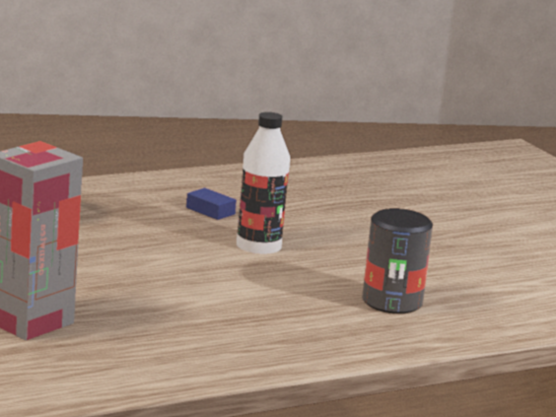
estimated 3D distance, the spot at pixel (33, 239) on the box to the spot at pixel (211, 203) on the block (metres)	0.48
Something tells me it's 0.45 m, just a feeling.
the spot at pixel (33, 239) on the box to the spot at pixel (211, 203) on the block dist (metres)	0.48
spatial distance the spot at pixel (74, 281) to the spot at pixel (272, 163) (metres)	0.35
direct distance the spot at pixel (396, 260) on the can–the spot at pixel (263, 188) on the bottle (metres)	0.23
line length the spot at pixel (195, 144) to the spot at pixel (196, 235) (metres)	2.68
